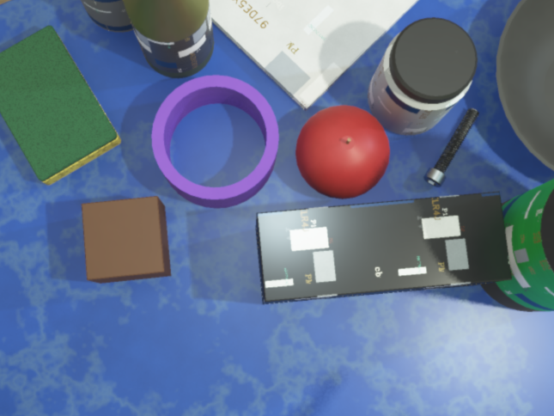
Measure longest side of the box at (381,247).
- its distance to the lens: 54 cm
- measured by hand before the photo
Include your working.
Depth ≈ 54.0 cm, as given
Edge pixels: (259, 258), (505, 236)
Size in the image = √((505 − 259)² + (258 − 236)²) = 247 px
Focal length ≈ 820 px
Real size = depth × size in the image ÷ focal length = 54.0 × 247 ÷ 820 = 16.3 cm
